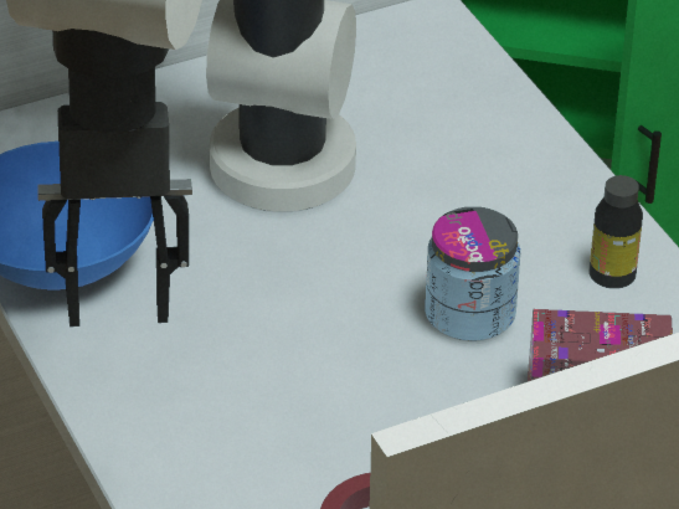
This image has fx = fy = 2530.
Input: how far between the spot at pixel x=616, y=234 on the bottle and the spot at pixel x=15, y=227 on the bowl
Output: 0.55 meters.
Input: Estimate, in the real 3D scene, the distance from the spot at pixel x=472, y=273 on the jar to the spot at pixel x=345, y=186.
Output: 0.25 meters.
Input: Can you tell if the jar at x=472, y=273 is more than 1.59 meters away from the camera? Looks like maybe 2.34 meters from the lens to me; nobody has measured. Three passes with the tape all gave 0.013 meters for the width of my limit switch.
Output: Yes.
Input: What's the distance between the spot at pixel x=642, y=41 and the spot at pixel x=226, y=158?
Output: 0.83 meters.
